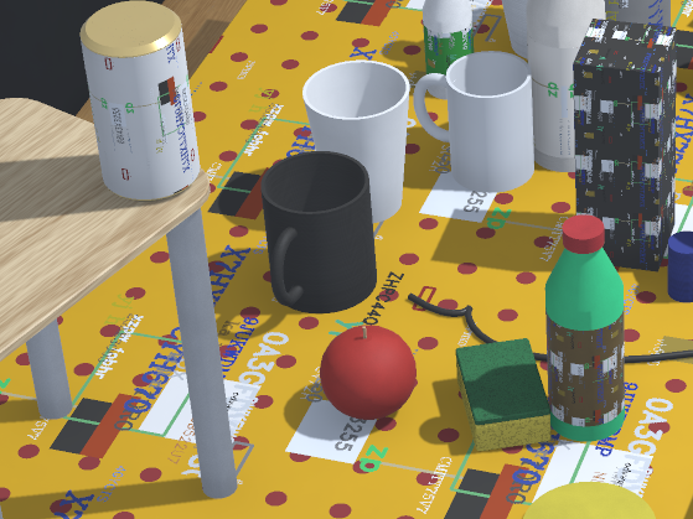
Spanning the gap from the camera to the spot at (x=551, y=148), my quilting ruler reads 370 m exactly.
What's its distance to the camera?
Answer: I think there's been a mix-up: it looks like 2.21 m, not 370 m.
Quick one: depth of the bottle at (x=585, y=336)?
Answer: 1.88 m
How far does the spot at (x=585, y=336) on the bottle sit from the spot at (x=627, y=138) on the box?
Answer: 0.22 m
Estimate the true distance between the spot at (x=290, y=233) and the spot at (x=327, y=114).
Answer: 0.13 m
